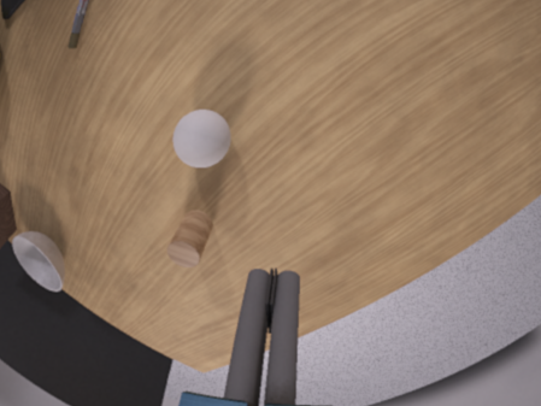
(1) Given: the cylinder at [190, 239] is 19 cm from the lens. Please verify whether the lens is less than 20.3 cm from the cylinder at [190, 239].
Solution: yes
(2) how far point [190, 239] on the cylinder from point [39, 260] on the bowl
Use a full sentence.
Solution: In the real scene, point [190, 239] on the cylinder and point [39, 260] on the bowl are separated by 28.9 cm, point to point.
